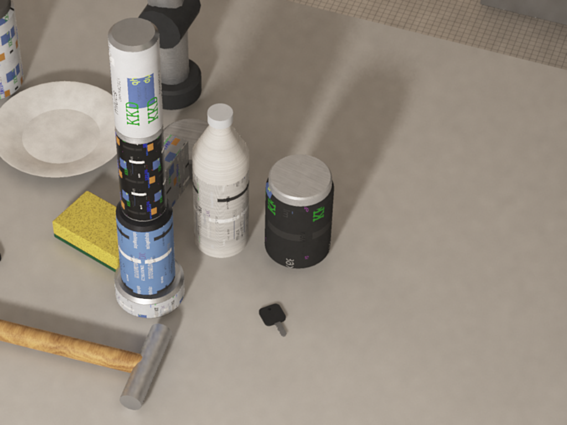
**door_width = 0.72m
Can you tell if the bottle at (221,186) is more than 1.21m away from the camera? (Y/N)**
Y

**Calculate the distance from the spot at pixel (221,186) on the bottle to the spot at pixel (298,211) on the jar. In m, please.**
approx 0.1m

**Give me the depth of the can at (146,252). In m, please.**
It's about 1.84m away.

